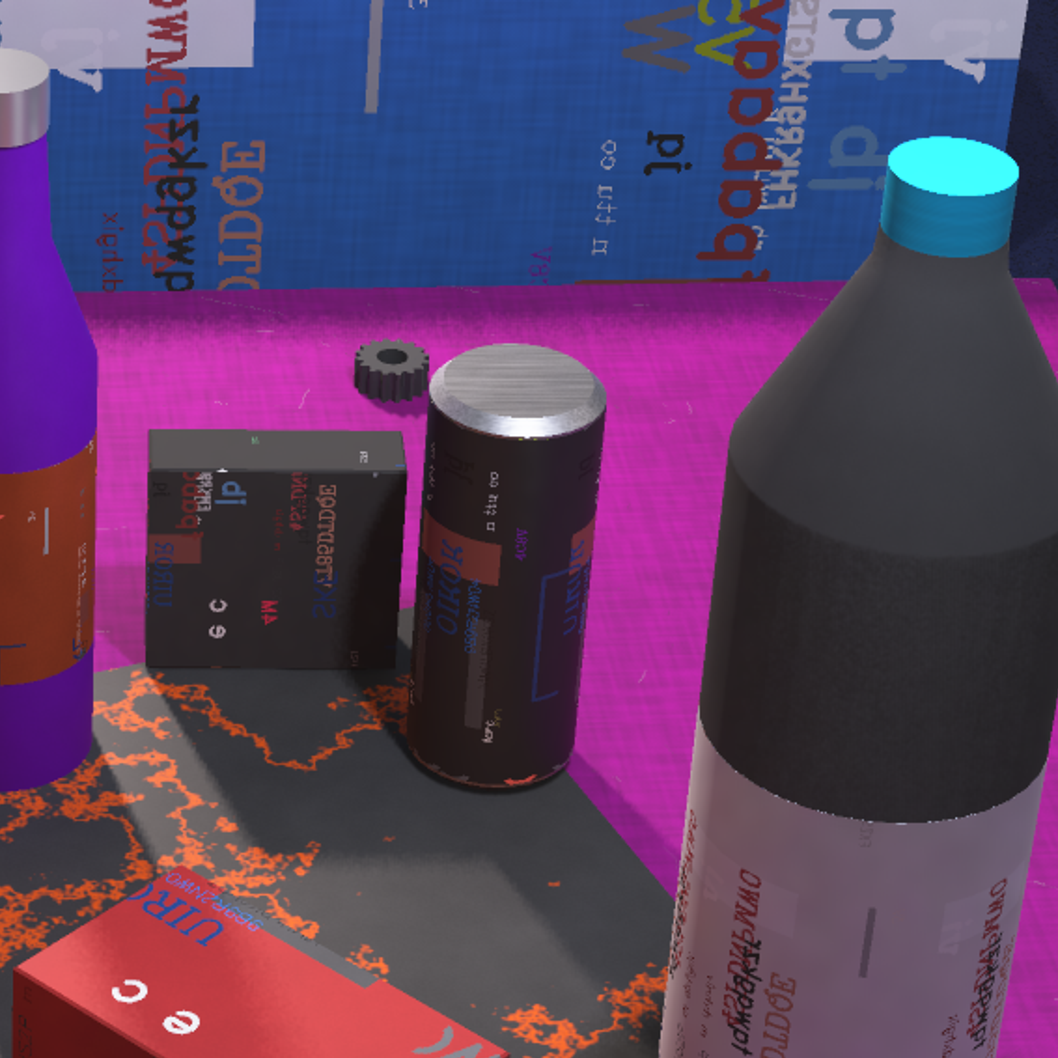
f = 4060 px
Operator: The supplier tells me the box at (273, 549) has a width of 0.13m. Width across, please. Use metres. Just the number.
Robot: 0.13
